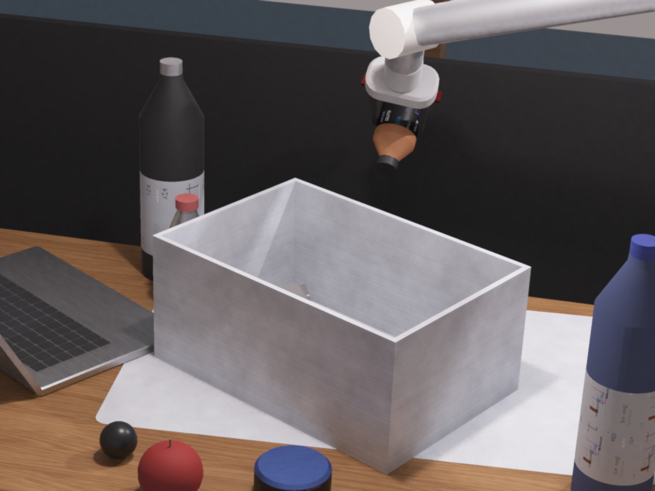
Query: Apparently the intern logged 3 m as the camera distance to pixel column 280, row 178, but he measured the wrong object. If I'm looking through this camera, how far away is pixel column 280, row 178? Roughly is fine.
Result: 2.3 m
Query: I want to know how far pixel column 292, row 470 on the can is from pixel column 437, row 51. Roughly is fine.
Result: 2.4 m
